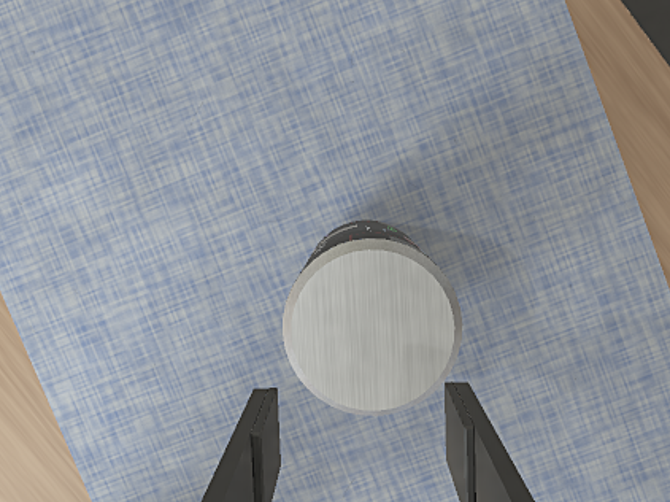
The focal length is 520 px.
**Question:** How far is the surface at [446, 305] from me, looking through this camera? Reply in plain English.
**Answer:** I'd say 8.2 inches.

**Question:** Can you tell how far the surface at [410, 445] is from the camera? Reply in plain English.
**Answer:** Roughly 13.1 inches.

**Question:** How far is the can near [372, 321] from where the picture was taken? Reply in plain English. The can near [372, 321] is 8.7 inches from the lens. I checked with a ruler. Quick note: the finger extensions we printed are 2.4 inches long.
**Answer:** That's 8.7 inches.

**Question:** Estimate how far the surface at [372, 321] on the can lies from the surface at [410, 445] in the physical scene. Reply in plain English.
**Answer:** Straight line: 6.5 inches.

